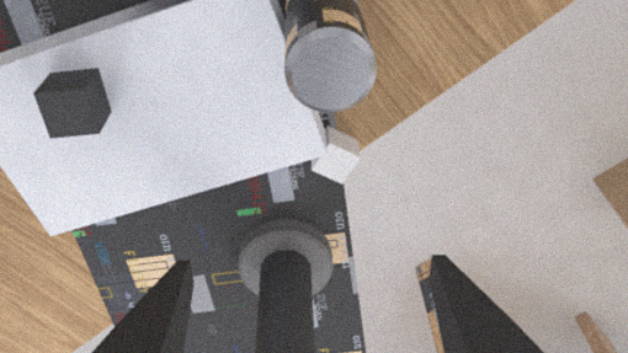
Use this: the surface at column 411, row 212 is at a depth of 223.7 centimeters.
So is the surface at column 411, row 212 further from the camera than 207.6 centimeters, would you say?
yes
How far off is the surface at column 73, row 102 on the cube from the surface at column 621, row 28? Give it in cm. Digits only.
181.3
